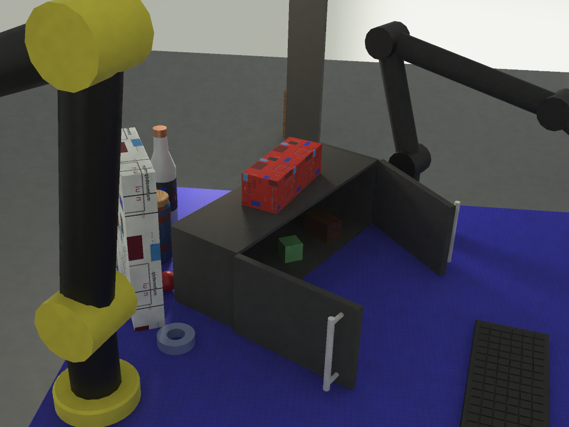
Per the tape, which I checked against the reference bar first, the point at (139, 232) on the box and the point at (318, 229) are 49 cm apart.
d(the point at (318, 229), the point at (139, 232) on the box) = 49 cm.
